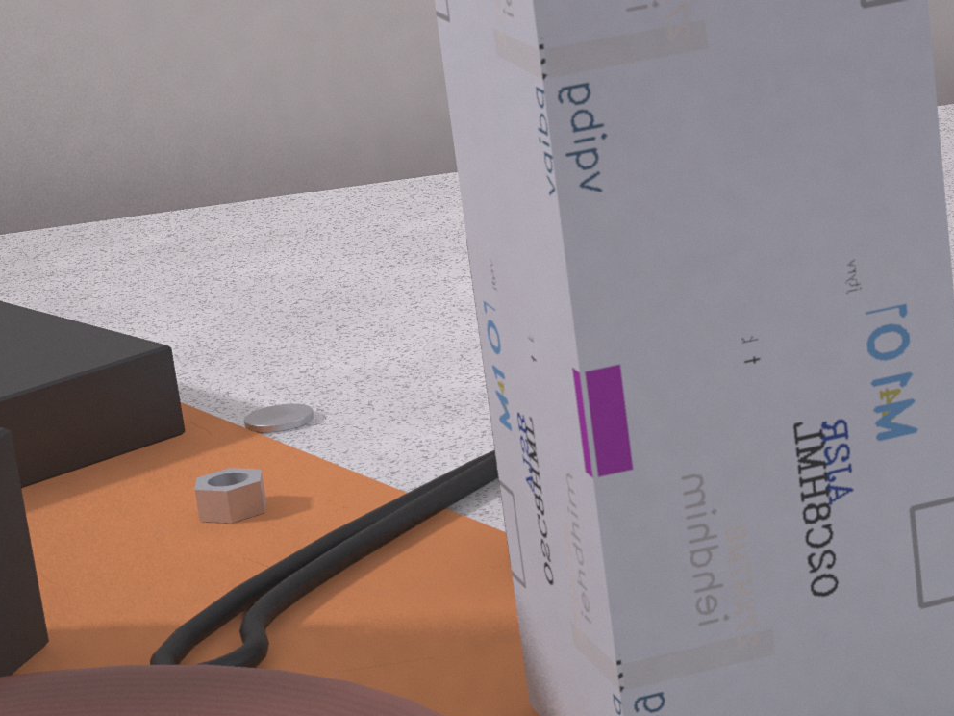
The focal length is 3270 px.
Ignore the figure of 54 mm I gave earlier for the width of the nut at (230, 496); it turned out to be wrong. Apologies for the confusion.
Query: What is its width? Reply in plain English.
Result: Approximately 17 mm.
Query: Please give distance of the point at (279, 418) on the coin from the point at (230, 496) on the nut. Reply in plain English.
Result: 78 mm or so.
